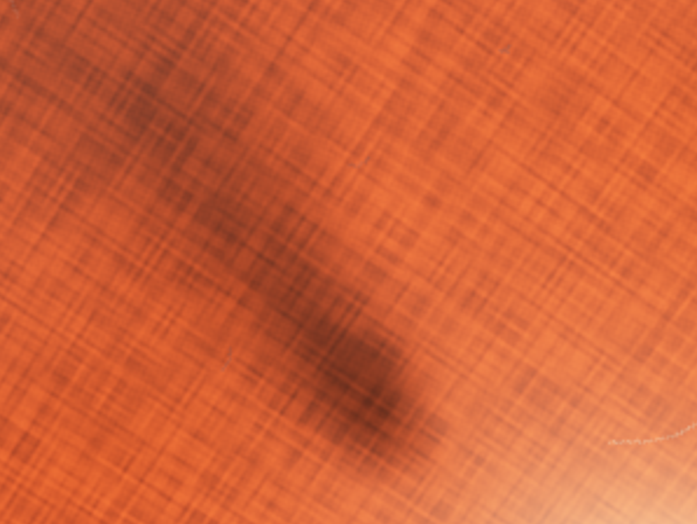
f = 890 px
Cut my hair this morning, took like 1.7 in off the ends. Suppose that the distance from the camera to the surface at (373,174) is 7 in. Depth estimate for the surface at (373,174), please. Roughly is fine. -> 7 in
